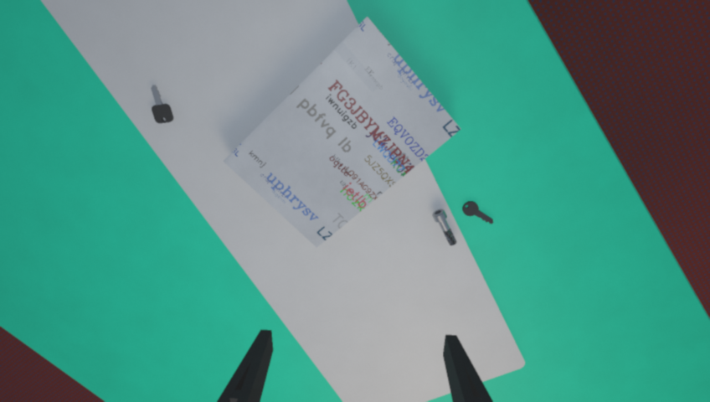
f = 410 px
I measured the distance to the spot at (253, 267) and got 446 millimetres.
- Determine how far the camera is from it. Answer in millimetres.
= 446
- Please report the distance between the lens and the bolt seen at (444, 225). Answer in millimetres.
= 407
